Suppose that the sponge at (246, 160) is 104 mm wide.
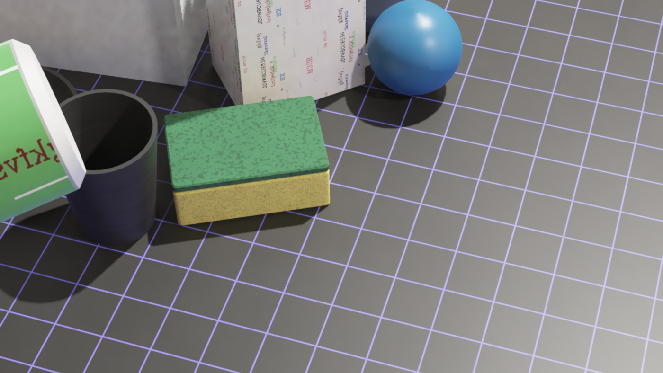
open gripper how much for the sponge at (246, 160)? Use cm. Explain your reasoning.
Actual span ≈ 10.4 cm, as given
No estimate is needed, so the answer is 10.4 cm.
